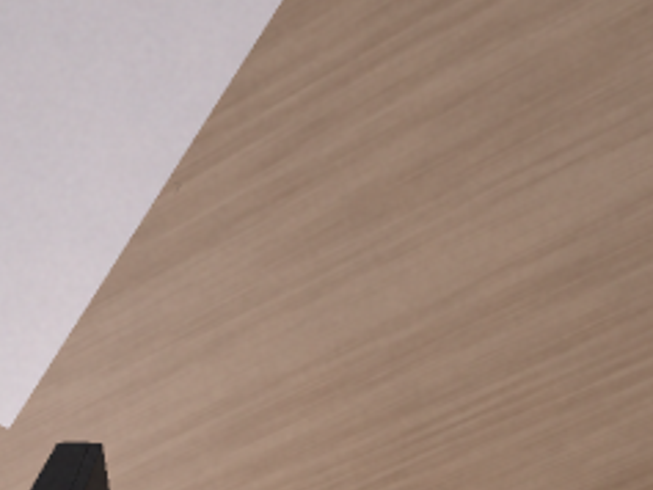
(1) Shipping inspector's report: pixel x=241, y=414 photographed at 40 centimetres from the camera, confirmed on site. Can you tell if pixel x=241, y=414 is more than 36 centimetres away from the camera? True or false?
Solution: True
